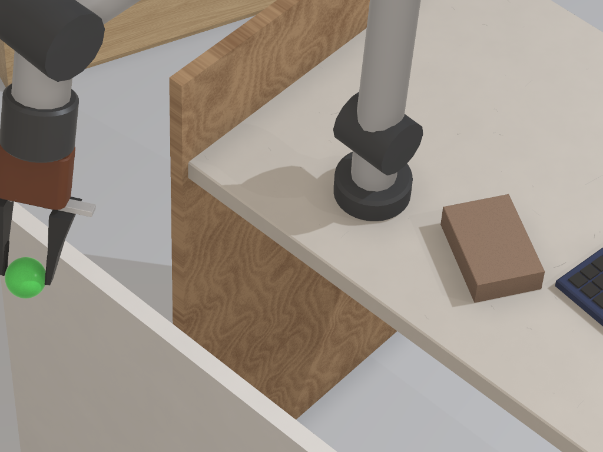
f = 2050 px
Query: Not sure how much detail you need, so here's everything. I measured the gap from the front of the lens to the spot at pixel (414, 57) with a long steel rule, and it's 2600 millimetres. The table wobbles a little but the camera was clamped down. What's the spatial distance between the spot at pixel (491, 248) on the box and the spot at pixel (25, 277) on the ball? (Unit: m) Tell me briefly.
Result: It comes to 0.62m.
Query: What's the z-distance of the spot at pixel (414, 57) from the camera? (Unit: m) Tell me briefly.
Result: It's 2.6m.
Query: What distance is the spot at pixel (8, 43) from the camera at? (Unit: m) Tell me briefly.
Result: 1.84m.
